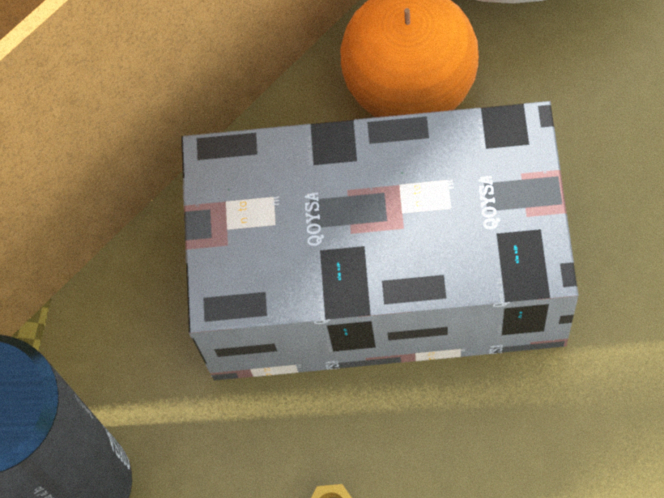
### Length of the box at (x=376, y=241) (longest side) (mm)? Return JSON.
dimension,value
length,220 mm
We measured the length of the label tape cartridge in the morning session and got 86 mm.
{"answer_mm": 220}

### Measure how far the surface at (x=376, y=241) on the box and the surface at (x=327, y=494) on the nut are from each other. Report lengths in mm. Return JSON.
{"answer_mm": 156}

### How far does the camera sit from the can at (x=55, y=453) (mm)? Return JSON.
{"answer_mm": 704}

